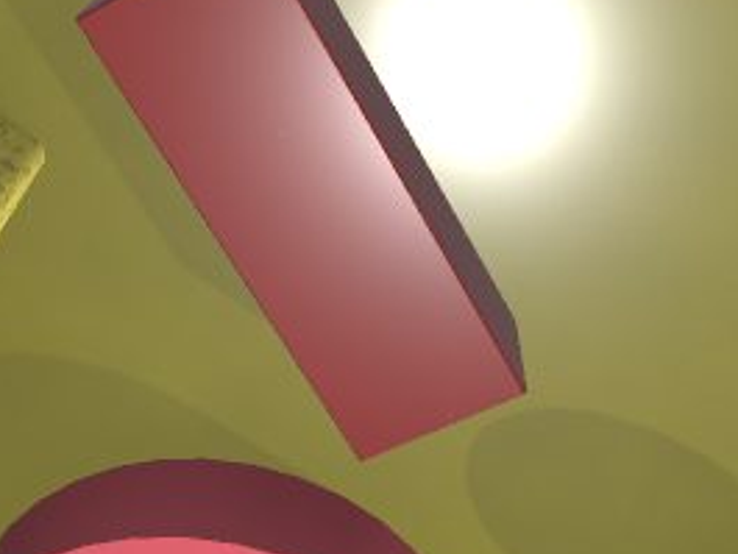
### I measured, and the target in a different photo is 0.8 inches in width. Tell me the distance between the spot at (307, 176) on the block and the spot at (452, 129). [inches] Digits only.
1.3

